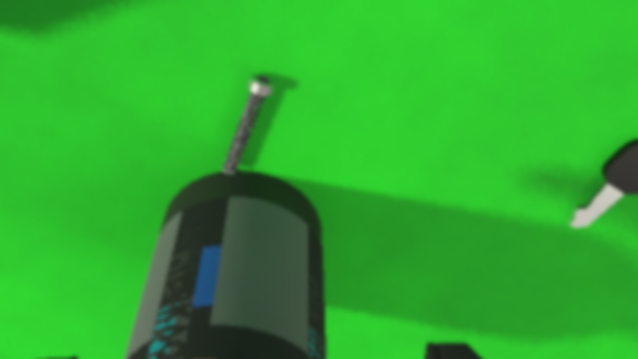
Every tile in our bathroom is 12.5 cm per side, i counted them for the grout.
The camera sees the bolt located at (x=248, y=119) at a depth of 19.7 cm.
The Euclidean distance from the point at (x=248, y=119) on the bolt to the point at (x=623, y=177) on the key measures 12.8 cm.
